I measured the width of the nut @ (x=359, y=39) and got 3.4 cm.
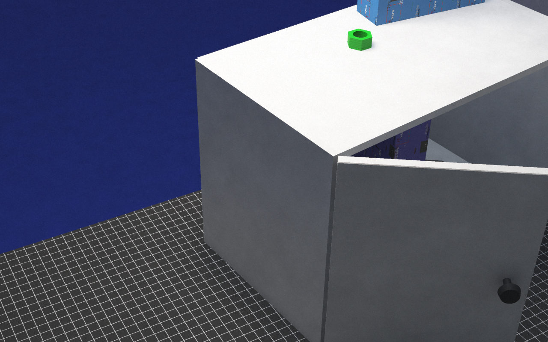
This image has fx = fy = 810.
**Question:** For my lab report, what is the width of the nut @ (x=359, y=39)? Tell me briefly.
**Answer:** The answer is 3.4 cm.

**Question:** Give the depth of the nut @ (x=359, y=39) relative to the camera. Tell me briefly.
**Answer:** 114.9 cm.

